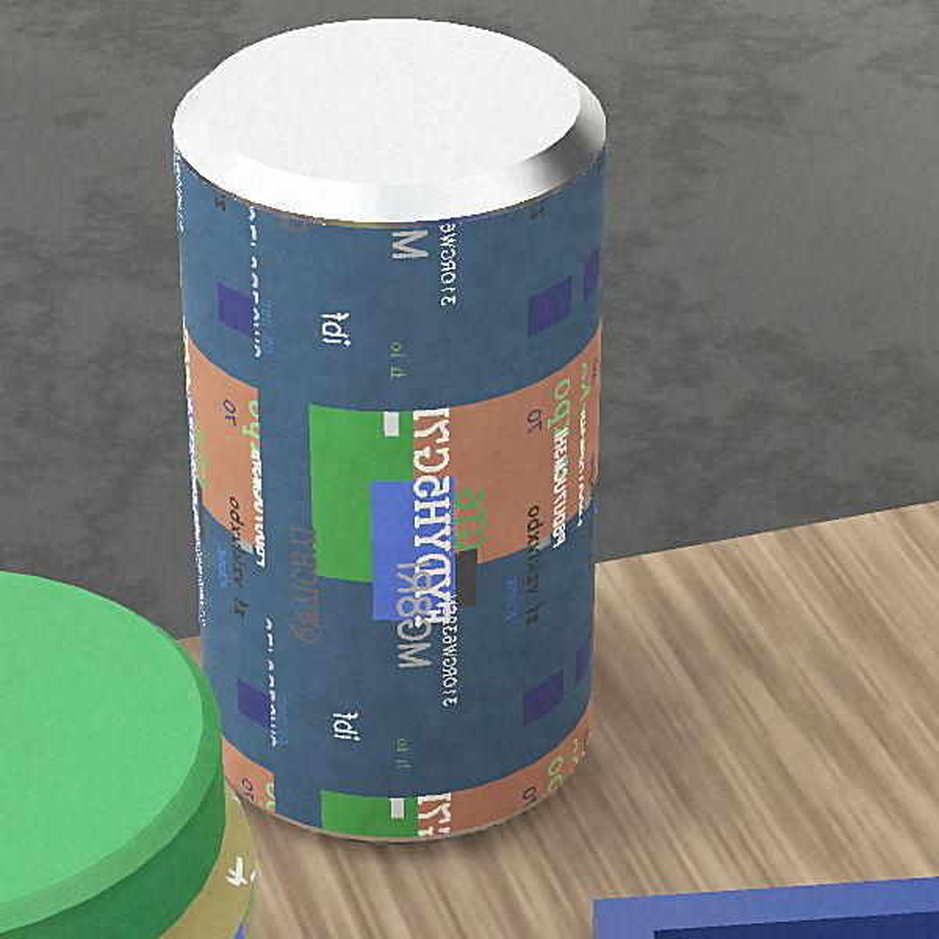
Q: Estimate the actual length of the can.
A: ~13.3 cm.
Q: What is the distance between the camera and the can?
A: ~46.9 cm.
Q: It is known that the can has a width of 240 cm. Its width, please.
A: It looks closer to 6.4 cm, so I'd double-check that 240 cm.
